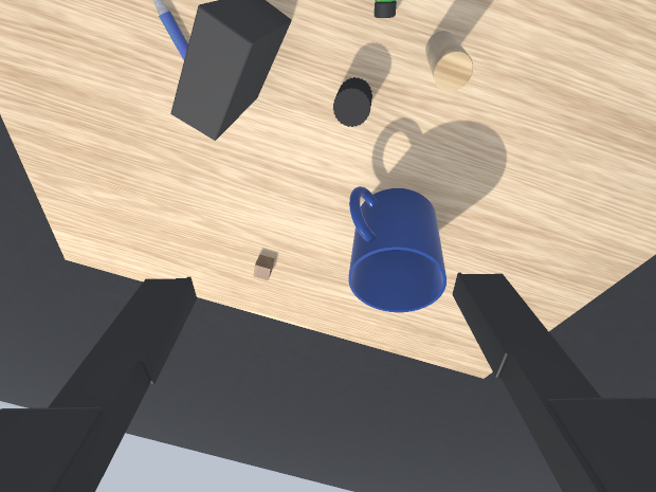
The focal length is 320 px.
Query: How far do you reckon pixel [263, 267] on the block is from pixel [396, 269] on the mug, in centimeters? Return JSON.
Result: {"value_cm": 17.4}
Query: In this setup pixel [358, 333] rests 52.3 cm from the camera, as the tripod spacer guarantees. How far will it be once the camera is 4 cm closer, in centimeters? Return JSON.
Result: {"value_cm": 48.3}
